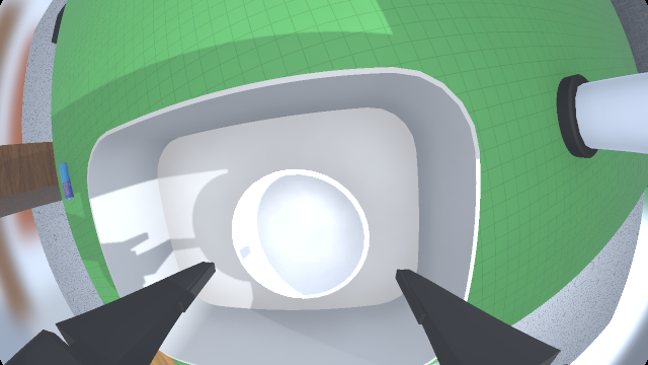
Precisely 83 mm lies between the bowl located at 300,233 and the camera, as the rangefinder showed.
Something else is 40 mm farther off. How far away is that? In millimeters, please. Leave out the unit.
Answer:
123
